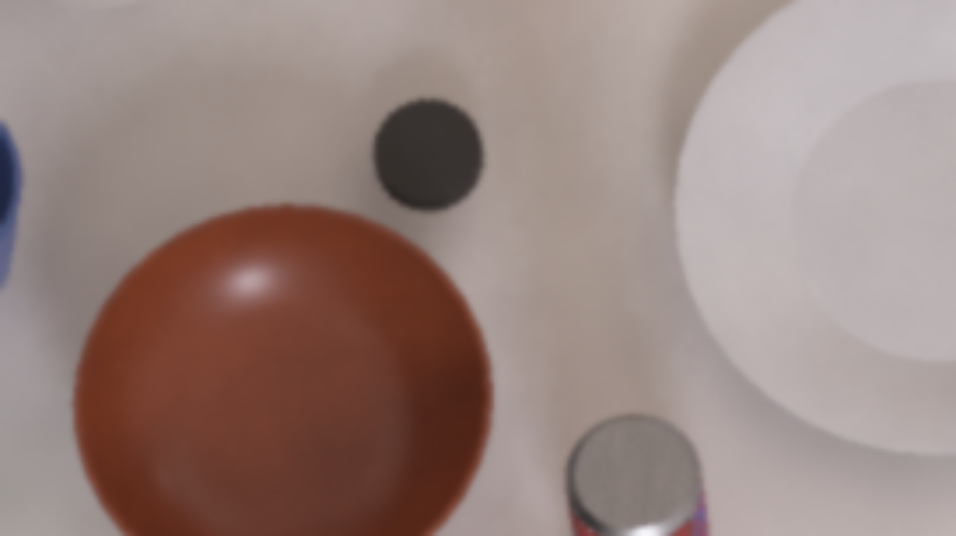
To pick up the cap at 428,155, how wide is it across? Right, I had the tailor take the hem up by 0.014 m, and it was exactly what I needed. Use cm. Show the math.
Distance: about 377.6 cm
Edge pixels: (372, 155), (481, 155)
Span in the image = 481 - 372 = 109 px
Focal length: about 9390 px
Real span = distance * span in the image / focal length = 377.6 * 109 / 9390 = 4.4 cm
